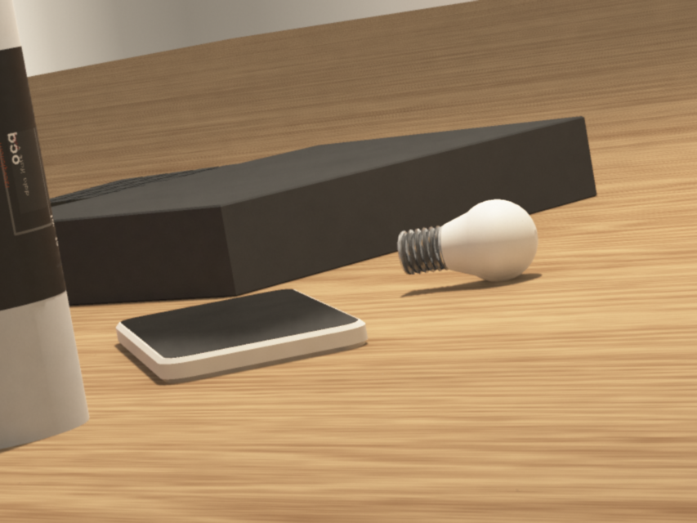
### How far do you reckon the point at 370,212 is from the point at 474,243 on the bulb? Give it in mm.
Looks like 173 millimetres.

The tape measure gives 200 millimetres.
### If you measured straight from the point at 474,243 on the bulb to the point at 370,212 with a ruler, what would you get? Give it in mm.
From what you told me, 200 millimetres.

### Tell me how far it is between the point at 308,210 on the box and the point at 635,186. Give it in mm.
It comes to 241 millimetres.

